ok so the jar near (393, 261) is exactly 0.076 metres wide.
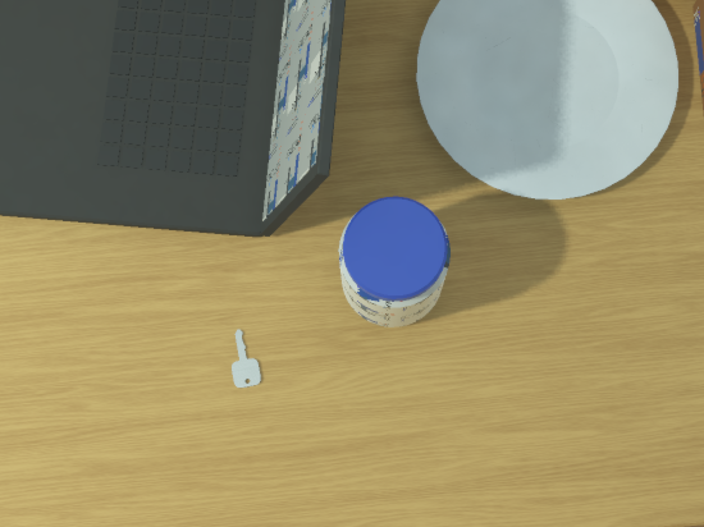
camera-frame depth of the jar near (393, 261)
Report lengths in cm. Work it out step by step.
Real size = 7.6 cm (from the question)
Edge pixels: (339, 262), (448, 262)
Size in pixels = 448 − 339 = 109 px
Focal length ≈ 1360 px
Distance from the camera = focal length × real size / size in pixels = 1360 × 7.6 / 109 = 94.8 cm
